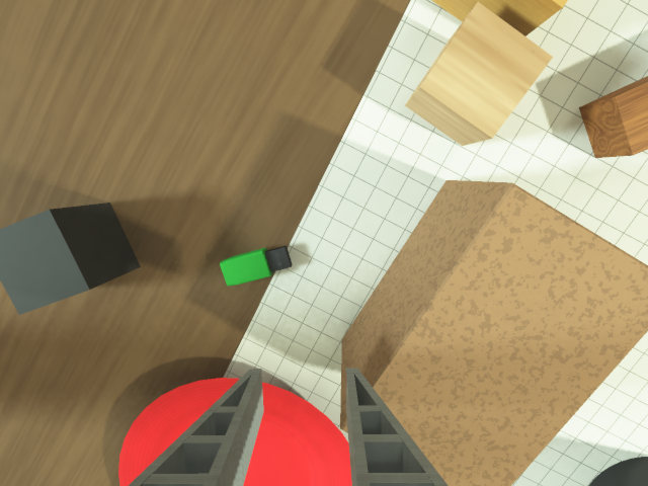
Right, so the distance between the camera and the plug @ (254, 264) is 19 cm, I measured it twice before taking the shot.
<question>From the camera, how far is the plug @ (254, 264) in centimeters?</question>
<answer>19</answer>
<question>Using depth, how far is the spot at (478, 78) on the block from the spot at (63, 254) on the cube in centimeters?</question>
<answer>20</answer>
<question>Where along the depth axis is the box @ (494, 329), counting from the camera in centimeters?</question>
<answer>12</answer>
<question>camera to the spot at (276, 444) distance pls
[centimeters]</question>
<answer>22</answer>
